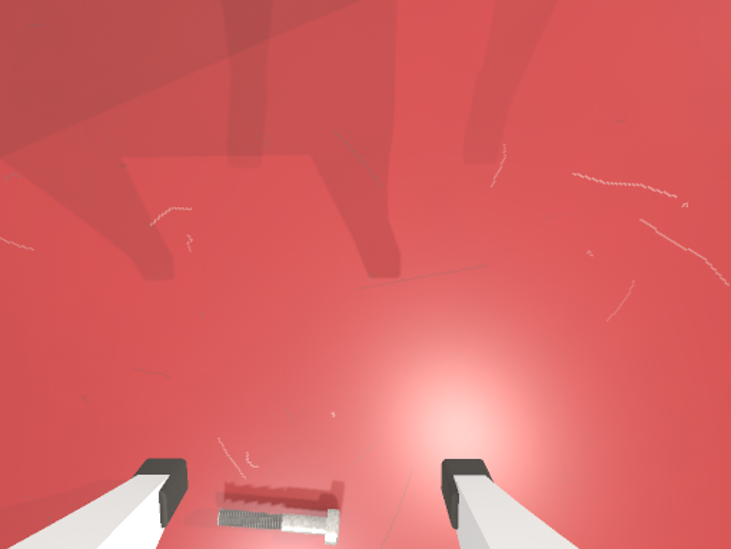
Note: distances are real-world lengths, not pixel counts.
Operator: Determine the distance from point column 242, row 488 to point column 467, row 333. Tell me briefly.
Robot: Estimated: 95 mm.
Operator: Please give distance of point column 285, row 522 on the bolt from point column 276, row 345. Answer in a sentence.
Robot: It's about 61 mm.
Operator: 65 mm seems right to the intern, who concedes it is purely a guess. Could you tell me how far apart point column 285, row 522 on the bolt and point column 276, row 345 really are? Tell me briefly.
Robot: Close to 61 mm.
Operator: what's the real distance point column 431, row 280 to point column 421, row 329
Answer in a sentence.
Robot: I get 16 mm.
